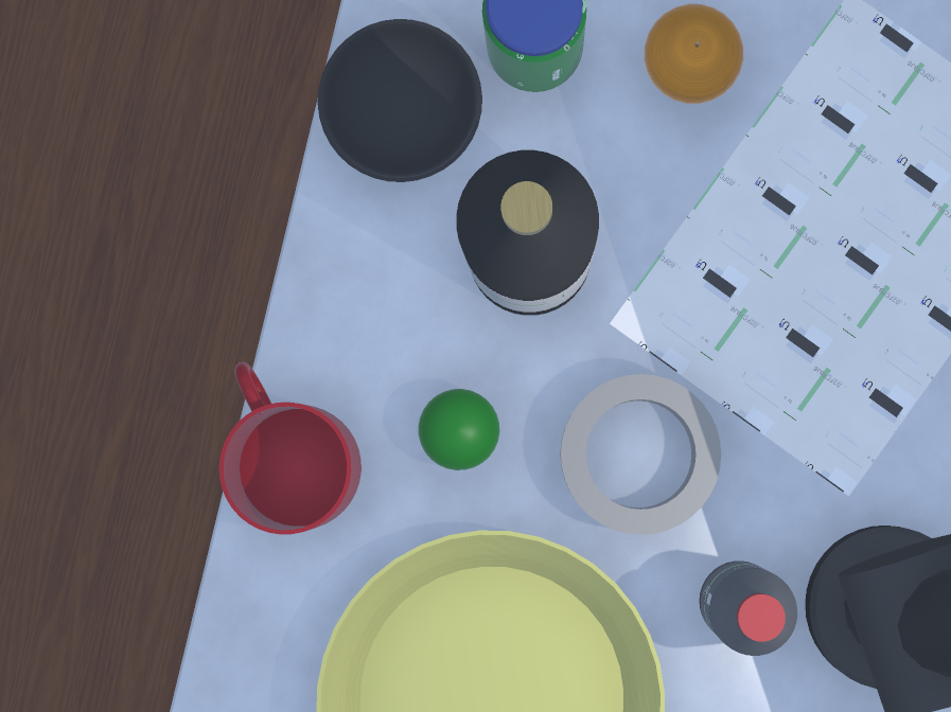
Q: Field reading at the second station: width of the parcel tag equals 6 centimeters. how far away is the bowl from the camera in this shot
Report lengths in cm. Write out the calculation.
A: True size ≈ 11.5 cm
Opposite edges: (318, 100), (481, 100)
Size in the image = 481 - 318 = 163 px
Focal length ≈ 2260 px
Depth = focal length * true size / size in the image = 2260 * 11.5 / 163 = 159.4 cm
